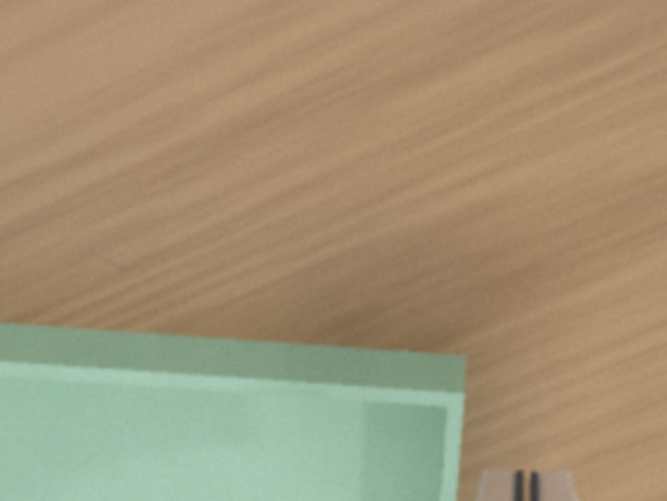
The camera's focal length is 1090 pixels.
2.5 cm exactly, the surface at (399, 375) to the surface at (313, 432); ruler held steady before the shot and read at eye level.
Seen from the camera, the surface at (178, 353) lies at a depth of 20.6 cm.
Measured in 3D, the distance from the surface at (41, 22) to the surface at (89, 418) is 7.4 cm.
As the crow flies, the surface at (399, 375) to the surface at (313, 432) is 2.5 cm.
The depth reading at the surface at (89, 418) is 21.8 cm.
